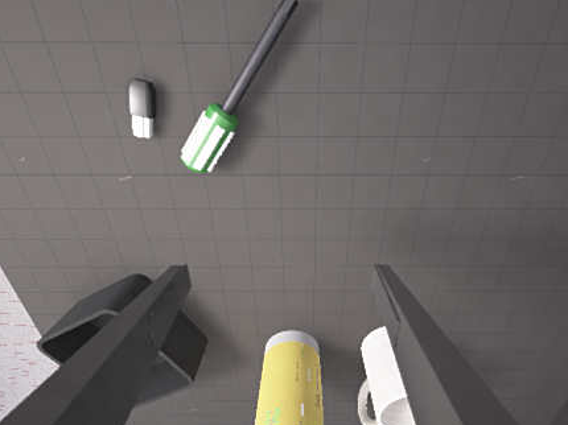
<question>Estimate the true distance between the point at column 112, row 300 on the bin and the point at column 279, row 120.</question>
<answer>0.22 m.</answer>
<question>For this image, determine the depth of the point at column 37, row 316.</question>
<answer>0.33 m.</answer>
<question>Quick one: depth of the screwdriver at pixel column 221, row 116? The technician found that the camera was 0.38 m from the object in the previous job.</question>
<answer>0.2 m.</answer>
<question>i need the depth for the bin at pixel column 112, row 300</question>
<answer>0.26 m.</answer>
